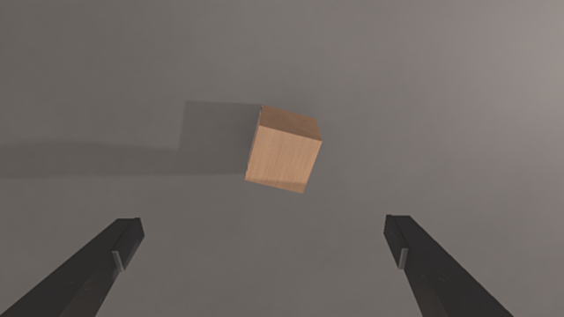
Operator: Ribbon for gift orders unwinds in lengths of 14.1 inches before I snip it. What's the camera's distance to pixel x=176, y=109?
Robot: 6.3 inches
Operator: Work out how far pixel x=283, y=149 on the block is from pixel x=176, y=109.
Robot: 2.4 inches
